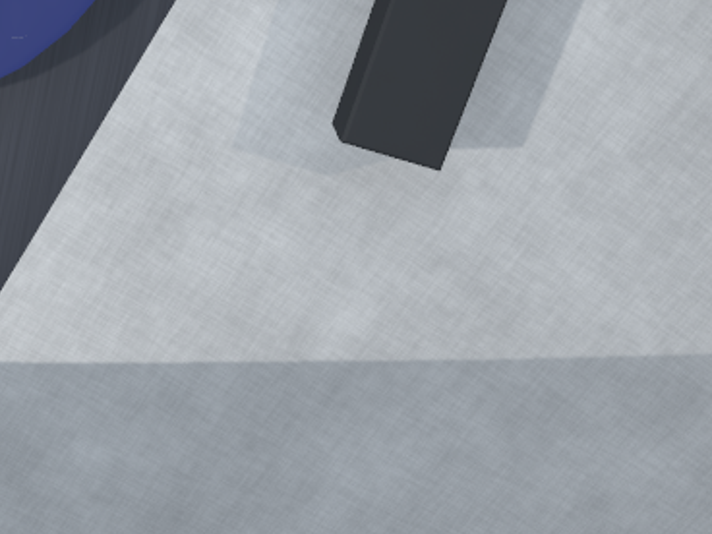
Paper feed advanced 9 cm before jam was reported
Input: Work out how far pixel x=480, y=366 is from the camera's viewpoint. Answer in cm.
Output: 45.8 cm
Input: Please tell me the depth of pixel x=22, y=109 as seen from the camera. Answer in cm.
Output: 38.6 cm
